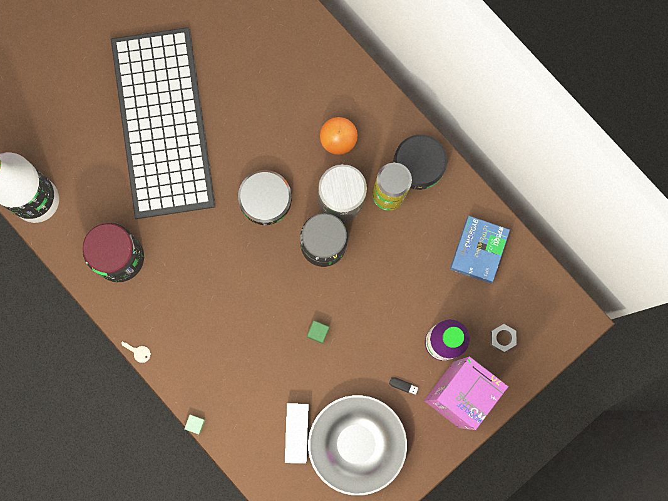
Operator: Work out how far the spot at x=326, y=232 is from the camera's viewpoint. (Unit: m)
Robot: 1.86
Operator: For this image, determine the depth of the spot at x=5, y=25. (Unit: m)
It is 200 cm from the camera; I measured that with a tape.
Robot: 2
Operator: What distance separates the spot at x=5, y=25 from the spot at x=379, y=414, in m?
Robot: 0.88
